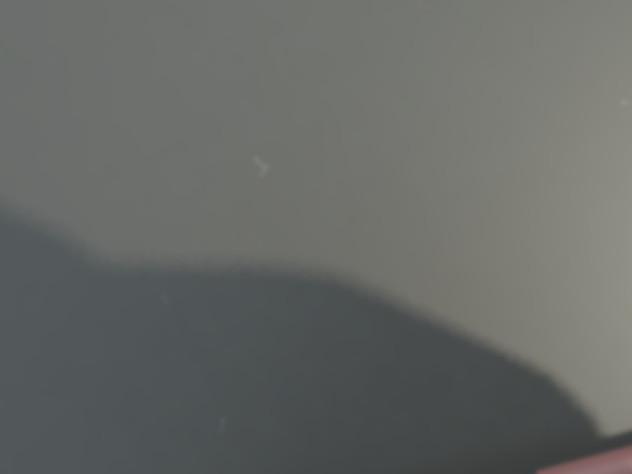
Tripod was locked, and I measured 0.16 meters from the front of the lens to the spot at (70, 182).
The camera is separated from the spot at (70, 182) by 0.16 meters.
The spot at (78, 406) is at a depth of 0.166 meters.
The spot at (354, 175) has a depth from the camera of 0.153 meters.
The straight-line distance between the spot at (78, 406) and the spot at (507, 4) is 0.093 meters.
